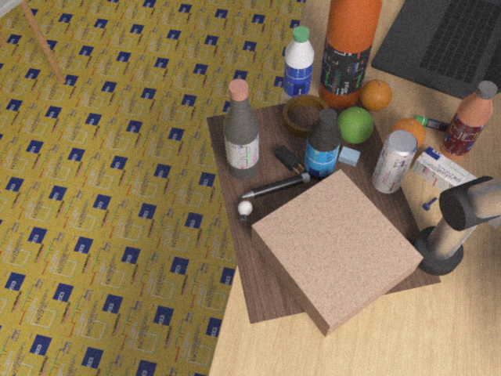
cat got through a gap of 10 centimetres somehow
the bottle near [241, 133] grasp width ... 6 centimetres.
